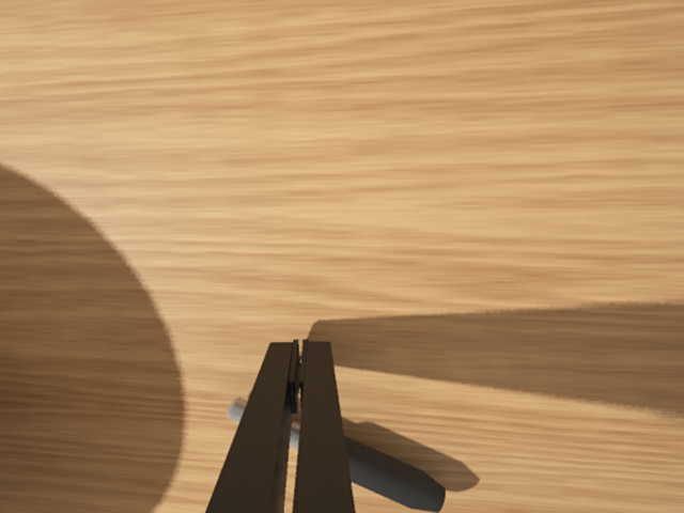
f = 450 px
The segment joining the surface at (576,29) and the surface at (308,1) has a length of 6 cm.
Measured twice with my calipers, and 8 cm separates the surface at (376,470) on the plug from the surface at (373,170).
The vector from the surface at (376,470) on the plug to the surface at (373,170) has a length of 8 cm.
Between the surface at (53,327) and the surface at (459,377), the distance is 12 cm.
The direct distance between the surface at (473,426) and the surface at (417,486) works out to 2 cm.
